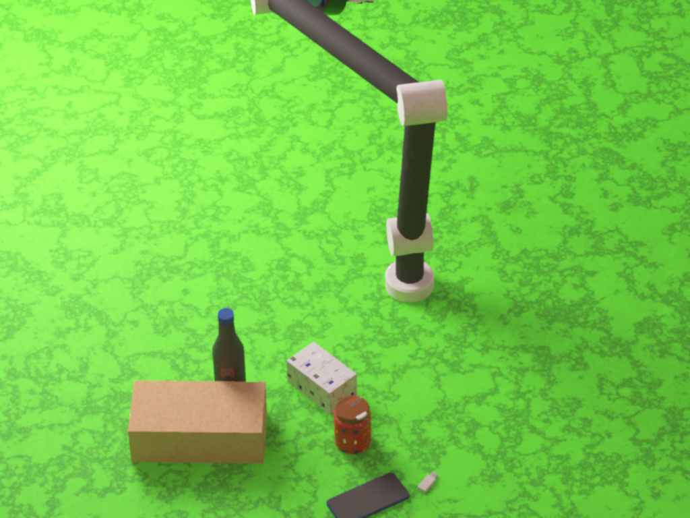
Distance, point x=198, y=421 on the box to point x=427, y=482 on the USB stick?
roughly 0.43 meters
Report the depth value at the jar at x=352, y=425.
roughly 4.42 meters
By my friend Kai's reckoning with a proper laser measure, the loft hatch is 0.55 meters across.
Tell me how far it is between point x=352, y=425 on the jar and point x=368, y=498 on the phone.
roughly 0.14 meters
